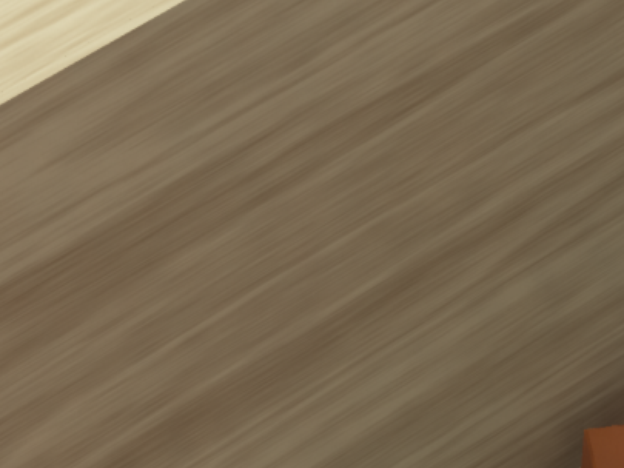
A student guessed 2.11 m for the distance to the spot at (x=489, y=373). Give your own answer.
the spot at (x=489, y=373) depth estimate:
1.76 m
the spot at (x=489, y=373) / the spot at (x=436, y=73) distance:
0.21 m
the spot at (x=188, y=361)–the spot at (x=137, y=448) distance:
0.04 m
